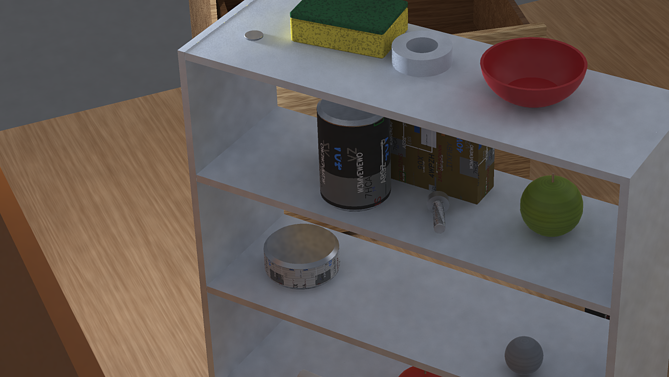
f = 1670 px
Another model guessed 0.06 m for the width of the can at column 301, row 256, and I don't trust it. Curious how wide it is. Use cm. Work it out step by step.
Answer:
Distance ≈ 185.6 cm
Endpoints: (264, 256), (339, 256)
Size in the image = 339 - 264 = 75 px
Real size = distance · size in the image / focal length = 185.6 · 75 / 1670 = 8.3 cm
